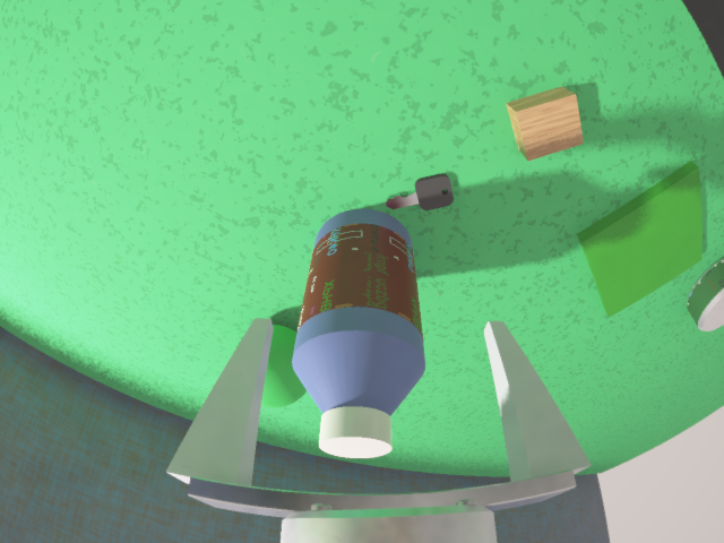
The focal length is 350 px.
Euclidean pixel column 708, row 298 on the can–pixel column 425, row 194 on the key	0.301 meters.
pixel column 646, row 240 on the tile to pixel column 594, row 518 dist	1.145 meters.
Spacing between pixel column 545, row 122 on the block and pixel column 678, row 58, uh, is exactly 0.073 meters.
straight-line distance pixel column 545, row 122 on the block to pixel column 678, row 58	0.073 meters.
